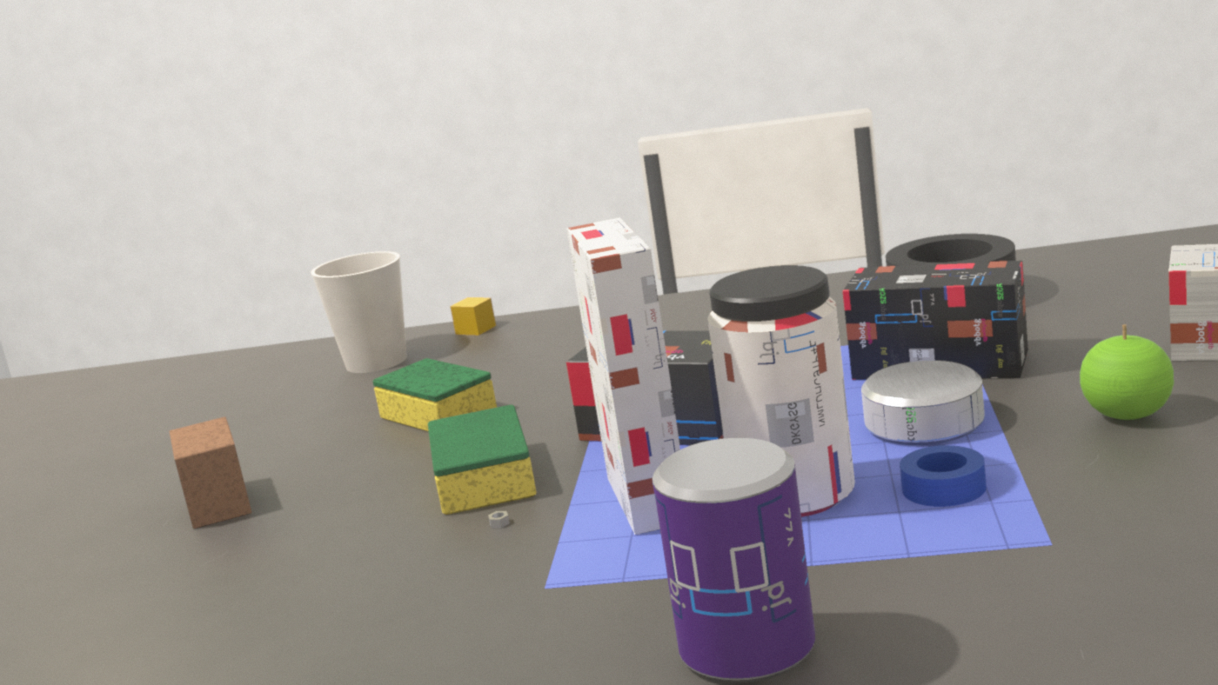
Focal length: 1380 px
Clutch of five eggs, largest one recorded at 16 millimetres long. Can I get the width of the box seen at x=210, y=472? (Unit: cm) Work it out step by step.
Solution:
Distance: about 101.7 cm
Opposite edges: (180, 480), (239, 465)
Apparent size = sqrt((239 - 180)^2 + (480 - 465)^2) = 61 px
Physical size = distance * apparent size / focal length = 101.7 * 61 / 1380 = 4.5 cm
